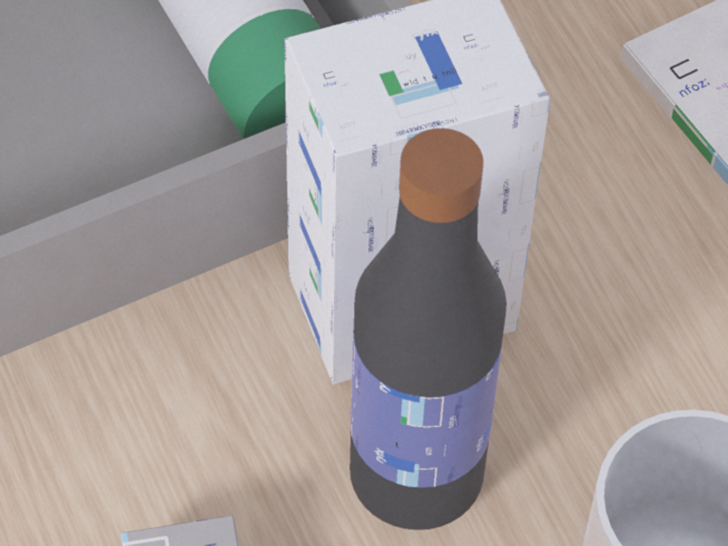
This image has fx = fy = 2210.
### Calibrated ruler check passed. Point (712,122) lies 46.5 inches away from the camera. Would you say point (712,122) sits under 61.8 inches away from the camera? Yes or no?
Yes

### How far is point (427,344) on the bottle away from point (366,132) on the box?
The distance from point (427,344) on the bottle to point (366,132) on the box is 3.8 inches.

